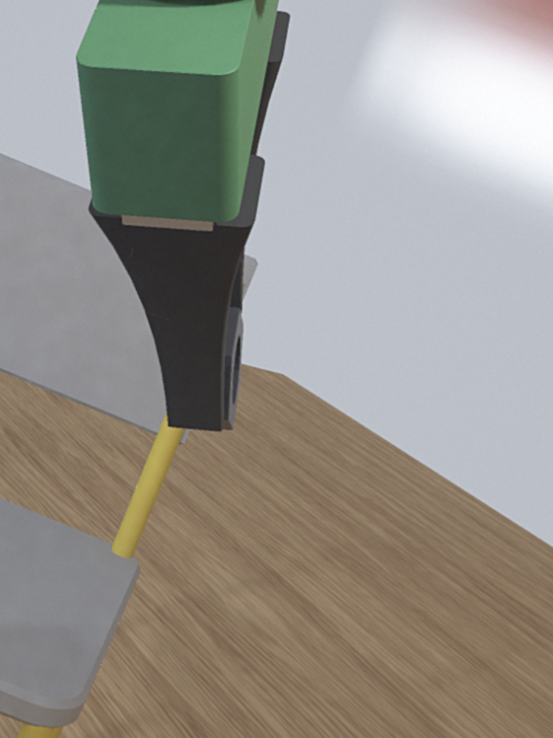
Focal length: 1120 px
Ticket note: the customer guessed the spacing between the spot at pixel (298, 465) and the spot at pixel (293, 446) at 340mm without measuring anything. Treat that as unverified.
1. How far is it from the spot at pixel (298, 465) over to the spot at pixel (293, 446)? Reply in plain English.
About 263mm, straight-line.
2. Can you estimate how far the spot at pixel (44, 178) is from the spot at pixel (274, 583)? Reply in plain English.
About 1752mm.
